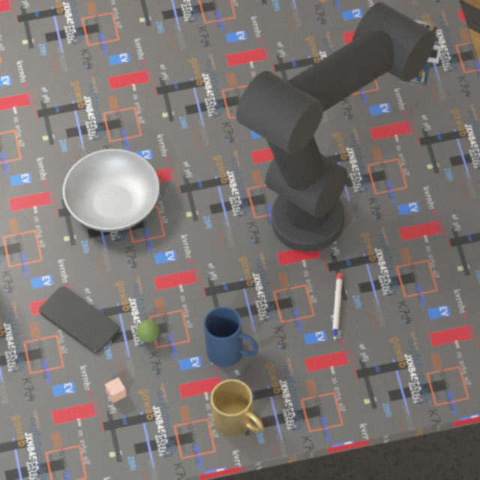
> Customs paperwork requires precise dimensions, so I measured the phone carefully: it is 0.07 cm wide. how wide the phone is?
About 0.07 m, going by the photo. Is 0.07 cm a typo?
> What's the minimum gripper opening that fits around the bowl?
Around 0.19 m.
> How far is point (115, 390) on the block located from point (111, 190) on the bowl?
Around 0.47 m.
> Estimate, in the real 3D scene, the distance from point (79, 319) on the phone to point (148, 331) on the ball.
Around 0.14 m.
